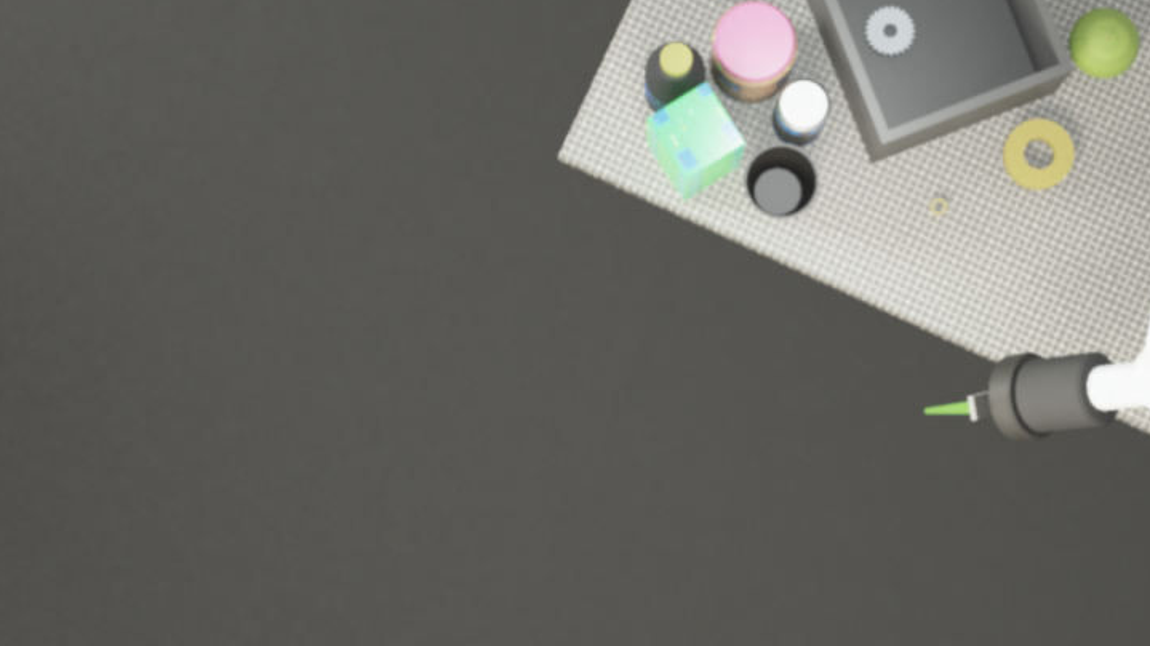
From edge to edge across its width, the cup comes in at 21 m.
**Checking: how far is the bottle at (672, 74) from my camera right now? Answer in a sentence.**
That's 3.35 m.

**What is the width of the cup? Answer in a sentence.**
That 21 m doesn't fit this picture. I'd estimate 0.08 m.

